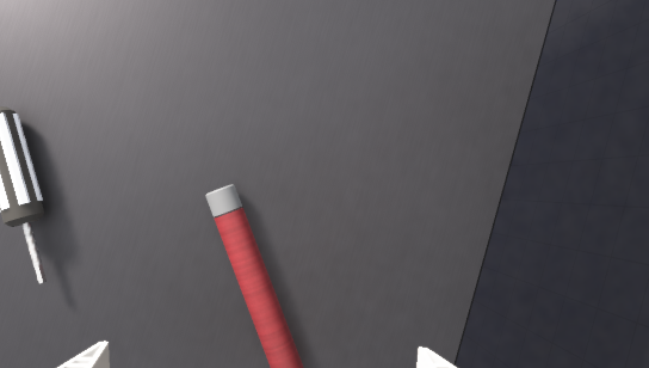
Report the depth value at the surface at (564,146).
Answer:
71.9 cm
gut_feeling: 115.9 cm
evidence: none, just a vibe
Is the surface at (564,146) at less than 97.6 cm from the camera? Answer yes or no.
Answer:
yes
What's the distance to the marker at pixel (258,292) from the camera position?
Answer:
27.6 cm
